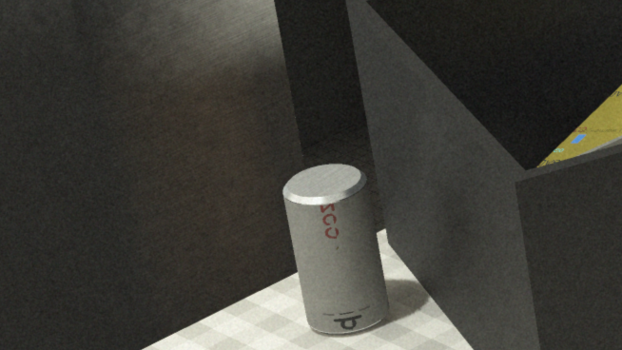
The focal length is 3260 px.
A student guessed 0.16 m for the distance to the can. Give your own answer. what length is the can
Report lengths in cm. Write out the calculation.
Distance from the camera: about 255.5 cm
Opposite edges: (321, 166), (351, 333)
Span in pixels = sqrt((351 - 321)^2 + (333 - 166)^2) = 170 px
Physical span = distance from the camera * span in pixels / focal length = 255.5 * 170 / 3260 = 13.3 cm
